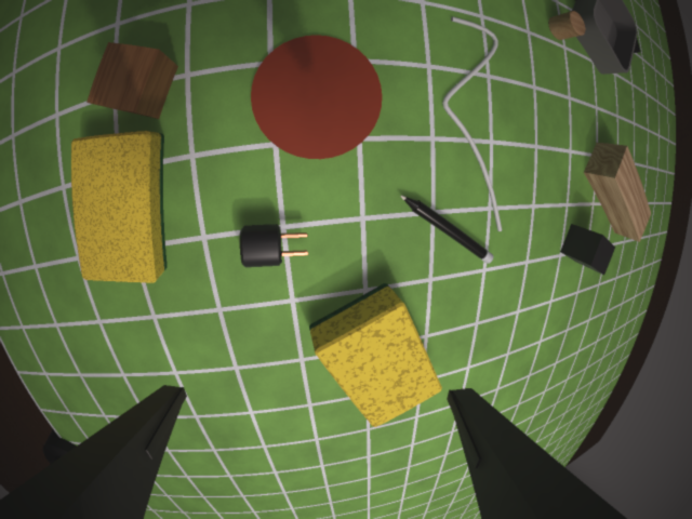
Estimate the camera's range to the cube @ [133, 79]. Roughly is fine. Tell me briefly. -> It's roughly 12 cm from the lens.
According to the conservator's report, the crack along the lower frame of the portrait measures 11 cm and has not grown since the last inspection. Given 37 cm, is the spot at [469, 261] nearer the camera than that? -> Yes.
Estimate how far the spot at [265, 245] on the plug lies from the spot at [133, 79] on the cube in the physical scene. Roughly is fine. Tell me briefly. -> Roughly 14 cm.
